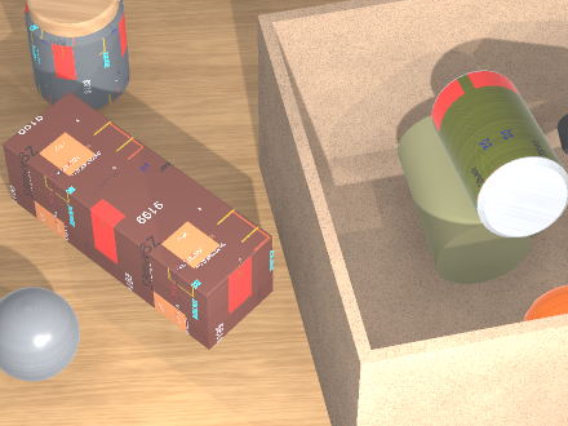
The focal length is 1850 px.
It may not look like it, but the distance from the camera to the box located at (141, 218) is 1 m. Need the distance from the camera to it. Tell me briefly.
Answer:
Along the camera's viewing axis, the box located at (141, 218) is 1 m out.
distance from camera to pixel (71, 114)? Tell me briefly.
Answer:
The distance from the camera to pixel (71, 114) is 1.04 m.
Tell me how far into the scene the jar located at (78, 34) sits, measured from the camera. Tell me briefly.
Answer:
The distance from the camera to the jar located at (78, 34) is 1.06 m.
